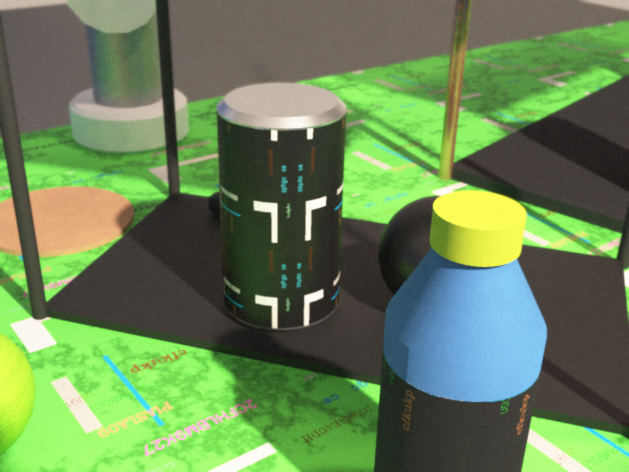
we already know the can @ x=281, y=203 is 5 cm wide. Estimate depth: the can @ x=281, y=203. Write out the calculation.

Physical span = 5.0 cm, as given
Opposite edges: (220, 207), (342, 207)
Apparent span = 342 − 220 = 122 px
Focal length ≈ 790 px
Depth = focal length × physical span ÷ apparent span = 790 × 5.0 ÷ 122 = 32.4 cm
